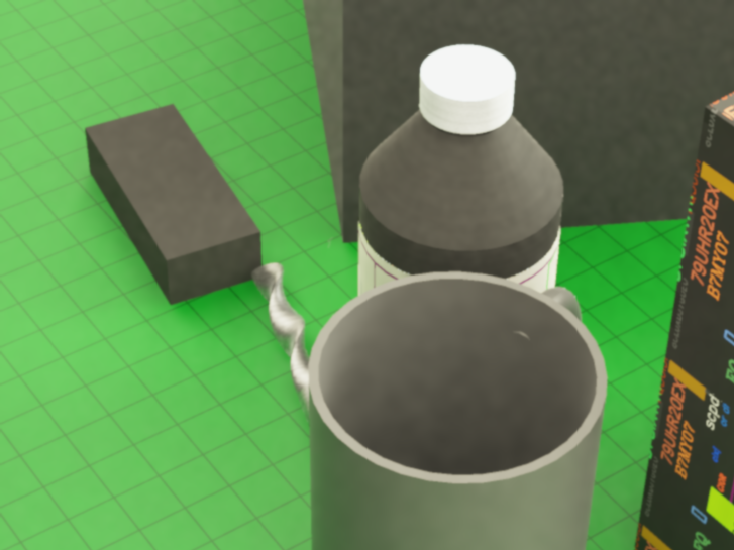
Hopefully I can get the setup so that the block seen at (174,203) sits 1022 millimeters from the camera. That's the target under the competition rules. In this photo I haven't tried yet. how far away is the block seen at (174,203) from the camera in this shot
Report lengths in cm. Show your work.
Real span ~ 4.4 cm
Edge pixels: (125, 229), (219, 172)
Span in the image = sqrt((219 - 125)**2 + (229 - 172)**2) = 110 px
Focal length ~ 1910 px
Distance from the camera = focal length * real span / span in the image = 1910 * 4.4 / 110 = 76.4 cm
